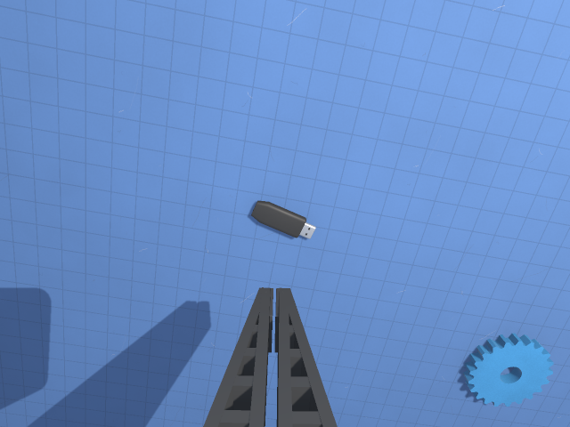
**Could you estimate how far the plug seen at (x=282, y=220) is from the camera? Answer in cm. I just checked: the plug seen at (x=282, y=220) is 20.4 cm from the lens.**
20.4 cm.

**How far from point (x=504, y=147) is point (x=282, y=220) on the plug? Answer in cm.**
12.4 cm.

